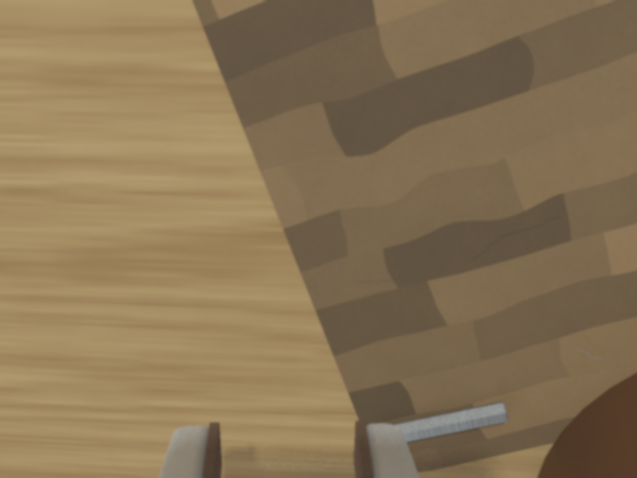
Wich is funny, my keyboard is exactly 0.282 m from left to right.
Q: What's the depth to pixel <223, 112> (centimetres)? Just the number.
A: 15.7
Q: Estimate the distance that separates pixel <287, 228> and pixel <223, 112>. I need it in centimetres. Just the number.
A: 3.1
